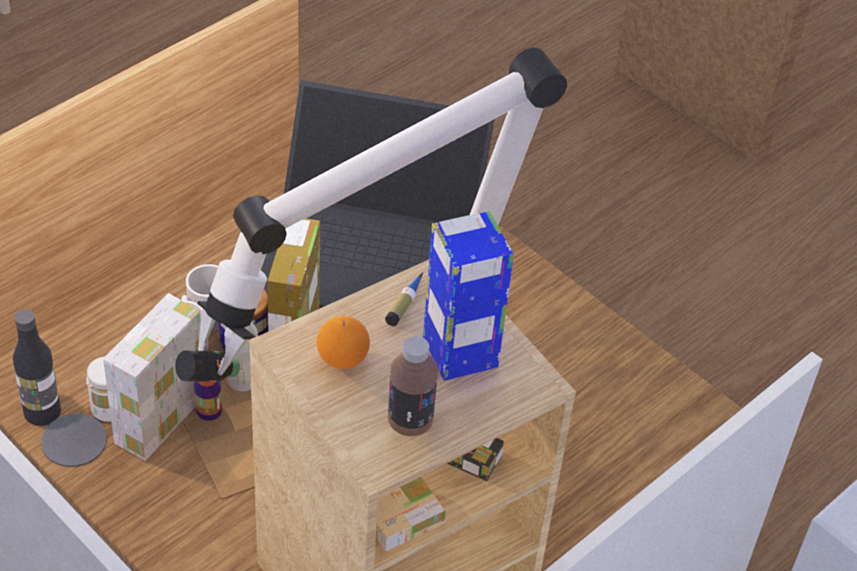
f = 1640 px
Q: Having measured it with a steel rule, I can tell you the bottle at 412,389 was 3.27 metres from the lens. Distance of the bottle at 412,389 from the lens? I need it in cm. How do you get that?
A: Depth = 327.0 cm (from the question)
So the depth is 327.0 cm.
